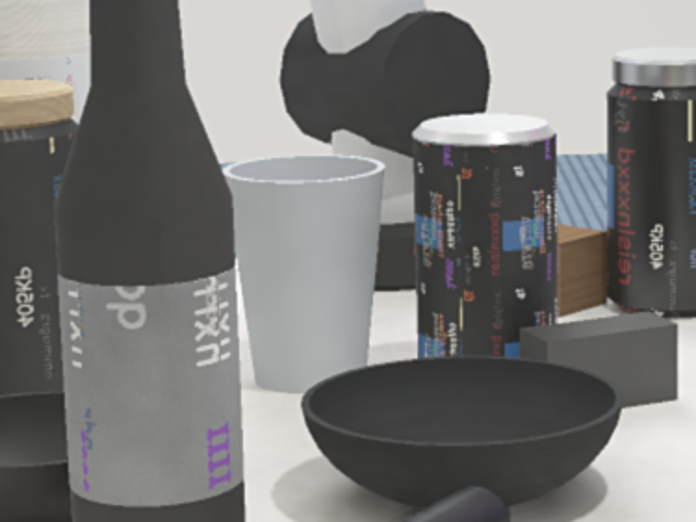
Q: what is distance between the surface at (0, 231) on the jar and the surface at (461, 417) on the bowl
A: The straight-line distance between the surface at (0, 231) on the jar and the surface at (461, 417) on the bowl is 230 millimetres.
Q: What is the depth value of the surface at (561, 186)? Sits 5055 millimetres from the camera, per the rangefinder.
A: Seen from the camera, the surface at (561, 186) lies at a depth of 5055 millimetres.
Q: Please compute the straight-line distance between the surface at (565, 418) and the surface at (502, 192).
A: The distance from the surface at (565, 418) to the surface at (502, 192) is 125 millimetres.
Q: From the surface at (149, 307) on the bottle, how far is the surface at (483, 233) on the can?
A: In the real scene, the surface at (149, 307) on the bottle and the surface at (483, 233) on the can are separated by 284 millimetres, point to point.
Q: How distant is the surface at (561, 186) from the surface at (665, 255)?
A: From the surface at (665, 255) to the surface at (561, 186) it is 3988 millimetres.
